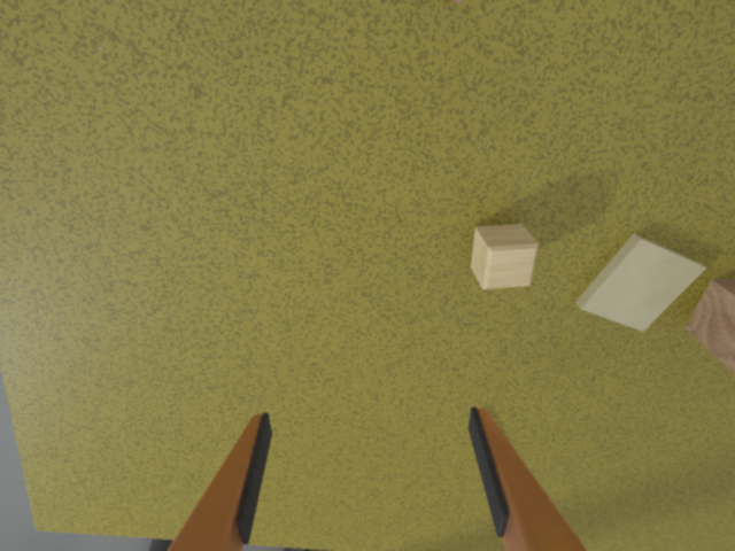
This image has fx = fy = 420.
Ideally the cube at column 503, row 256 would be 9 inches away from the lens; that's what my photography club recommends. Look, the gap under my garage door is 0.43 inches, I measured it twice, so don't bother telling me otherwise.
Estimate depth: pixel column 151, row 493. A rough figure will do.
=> 12 inches.
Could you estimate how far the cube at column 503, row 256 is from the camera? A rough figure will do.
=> 7 inches.
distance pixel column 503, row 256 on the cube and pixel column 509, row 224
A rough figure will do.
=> 1 inch.
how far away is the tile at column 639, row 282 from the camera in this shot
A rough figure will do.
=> 9 inches.
